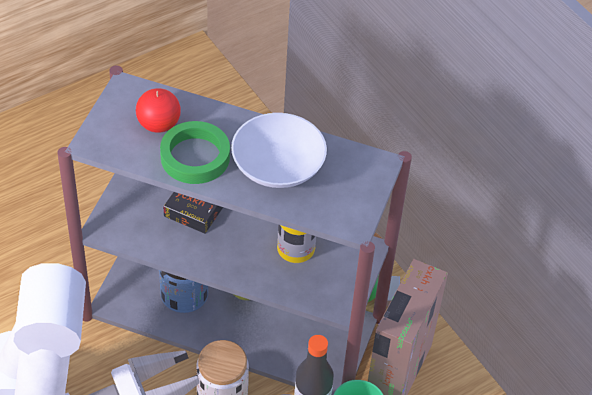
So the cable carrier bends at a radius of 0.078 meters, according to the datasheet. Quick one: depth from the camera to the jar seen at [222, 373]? ~2.18 meters
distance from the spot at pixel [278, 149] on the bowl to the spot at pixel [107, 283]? ~0.52 meters
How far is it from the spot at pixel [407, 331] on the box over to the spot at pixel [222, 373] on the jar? ~0.31 meters
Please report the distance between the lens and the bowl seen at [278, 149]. ~2.04 meters
